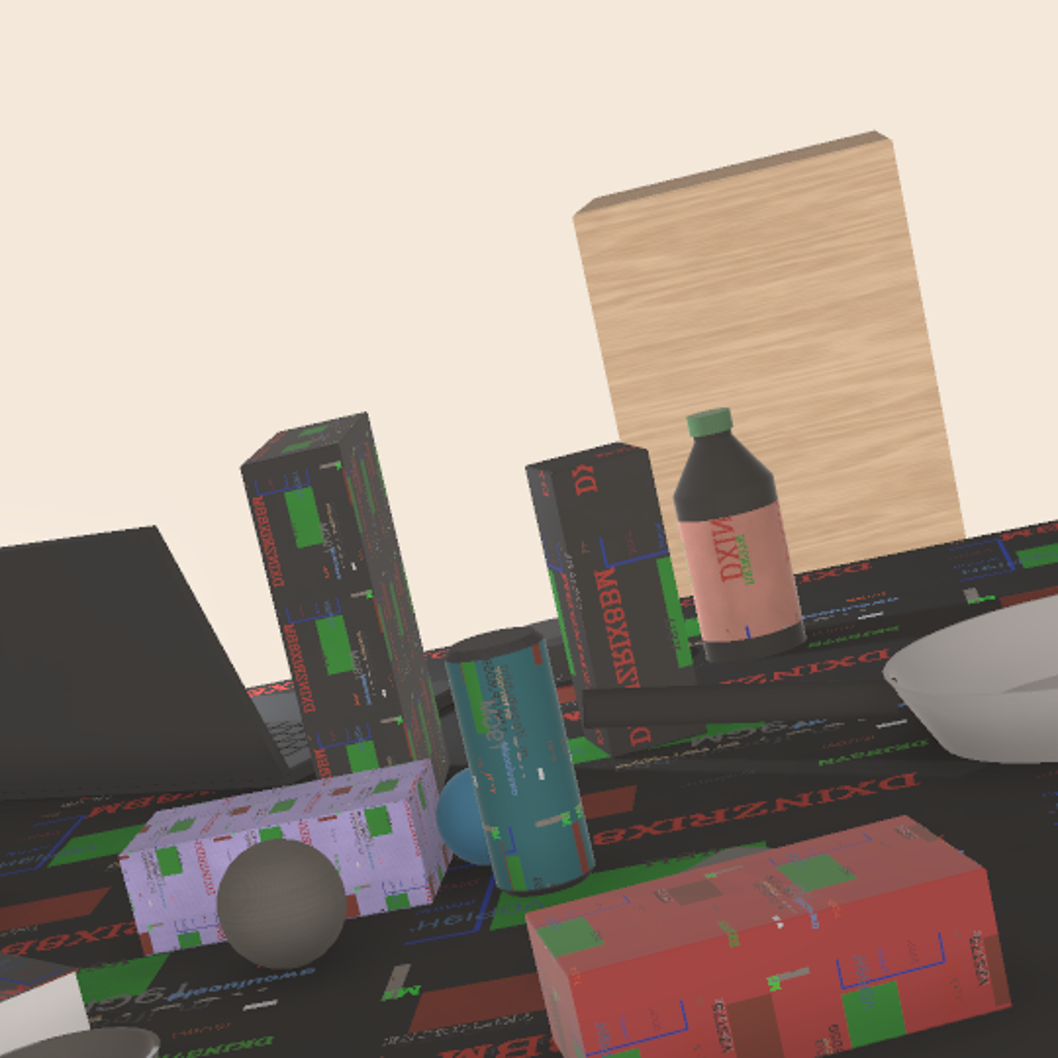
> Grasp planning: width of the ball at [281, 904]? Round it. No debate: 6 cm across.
The span of the ball at [281, 904] from edge to edge is 6 cm.
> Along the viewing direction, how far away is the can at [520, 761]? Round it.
Relative to the camera, the can at [520, 761] sits at a depth of 129 cm.
